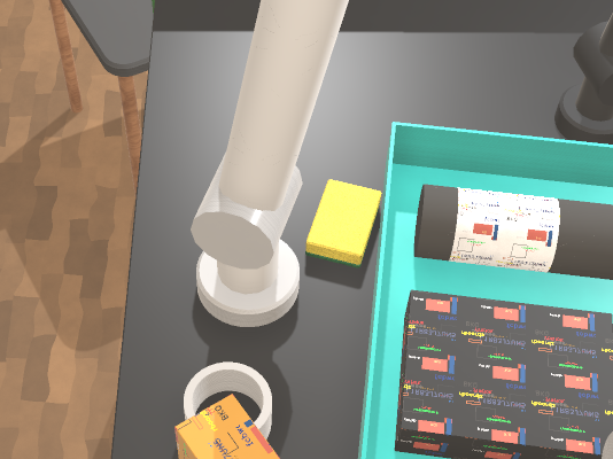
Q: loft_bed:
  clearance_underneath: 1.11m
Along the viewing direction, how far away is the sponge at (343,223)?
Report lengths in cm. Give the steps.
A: True size ≈ 7.0 cm
Edge pixels: (316, 214), (370, 231)
Size in pixels = √((370 - 316)² + (231 - 214)²) = 57 px
Focal length ≈ 1020 px
Depth = focal length × true size / size in pixels = 1020 × 7.0 / 57 = 125.3 cm
